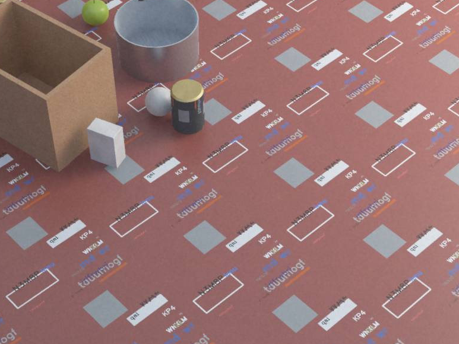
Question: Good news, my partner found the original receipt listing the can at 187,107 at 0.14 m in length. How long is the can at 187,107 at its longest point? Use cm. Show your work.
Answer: Real size ≈ 14.0 cm (given)
No estimate is needed, so the answer is 14.0 cm.
